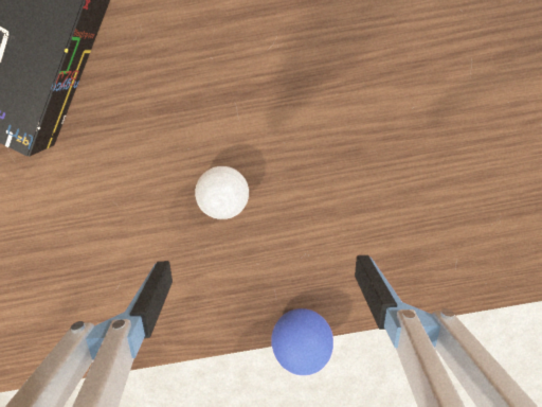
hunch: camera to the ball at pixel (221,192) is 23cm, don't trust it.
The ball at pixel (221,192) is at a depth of 22.7cm.
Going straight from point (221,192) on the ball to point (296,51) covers 11.1cm.
